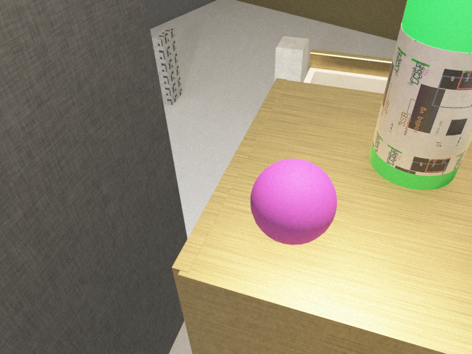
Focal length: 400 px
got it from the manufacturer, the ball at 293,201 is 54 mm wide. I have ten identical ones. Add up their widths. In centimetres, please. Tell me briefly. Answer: That would be 54 cm.
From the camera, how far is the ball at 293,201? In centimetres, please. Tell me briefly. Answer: That's 23.7 cm.
